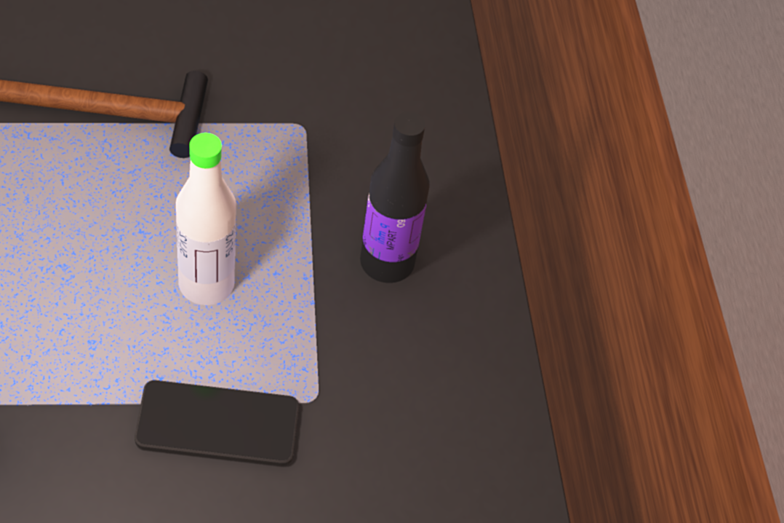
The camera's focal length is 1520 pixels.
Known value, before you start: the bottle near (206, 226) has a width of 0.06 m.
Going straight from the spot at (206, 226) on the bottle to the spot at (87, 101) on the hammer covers 0.33 m.
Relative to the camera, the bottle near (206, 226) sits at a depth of 1.56 m.
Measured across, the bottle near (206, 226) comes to 0.06 m.
